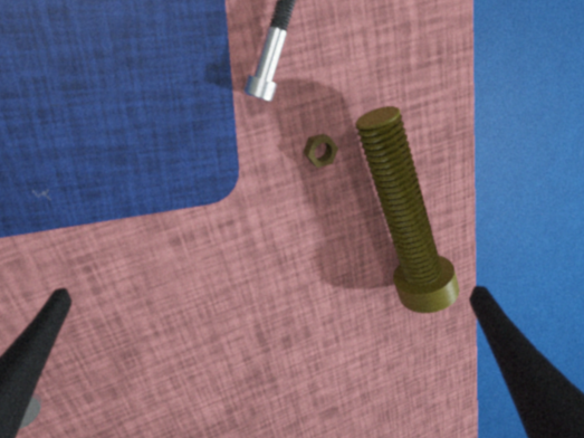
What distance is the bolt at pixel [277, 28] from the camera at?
16.5 centimeters
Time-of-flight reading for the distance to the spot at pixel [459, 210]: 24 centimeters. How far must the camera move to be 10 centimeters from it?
14 centimeters
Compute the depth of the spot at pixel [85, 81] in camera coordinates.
15.3 centimeters
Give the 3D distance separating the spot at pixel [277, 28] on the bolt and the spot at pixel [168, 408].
18.7 centimeters
